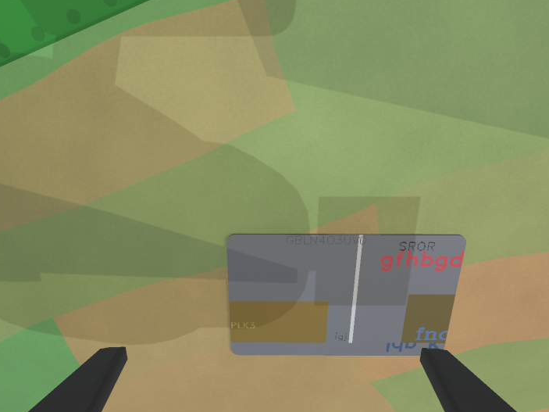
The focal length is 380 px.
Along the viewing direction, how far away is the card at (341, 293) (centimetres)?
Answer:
14.5 centimetres
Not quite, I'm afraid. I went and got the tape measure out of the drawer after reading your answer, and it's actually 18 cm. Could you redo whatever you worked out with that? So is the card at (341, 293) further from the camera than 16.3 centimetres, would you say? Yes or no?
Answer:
Yes
